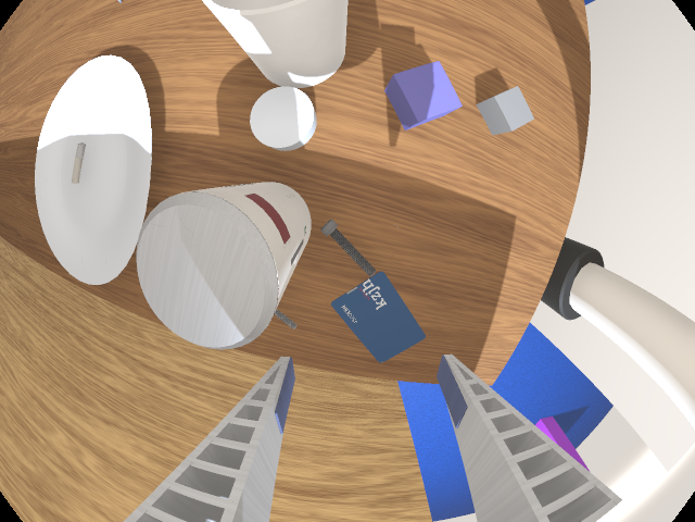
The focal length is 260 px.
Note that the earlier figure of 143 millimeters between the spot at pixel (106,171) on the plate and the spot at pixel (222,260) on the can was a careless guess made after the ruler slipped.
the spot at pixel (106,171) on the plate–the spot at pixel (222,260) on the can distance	237 millimeters
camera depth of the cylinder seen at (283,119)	155 millimeters
